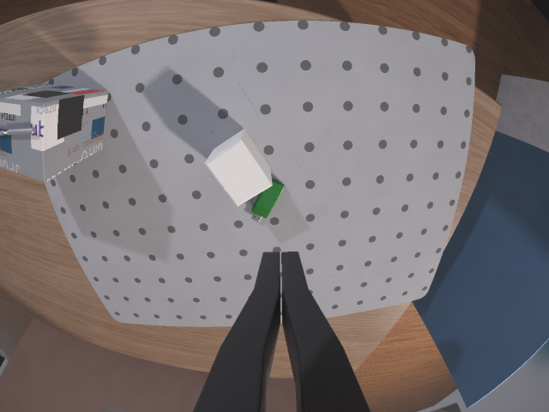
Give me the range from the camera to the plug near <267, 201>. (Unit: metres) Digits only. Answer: 0.211
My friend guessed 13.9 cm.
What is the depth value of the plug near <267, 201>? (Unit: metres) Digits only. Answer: 0.211
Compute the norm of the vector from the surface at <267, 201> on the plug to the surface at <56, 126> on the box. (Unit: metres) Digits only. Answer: 0.171
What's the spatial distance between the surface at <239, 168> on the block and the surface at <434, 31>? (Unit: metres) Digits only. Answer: 1.144
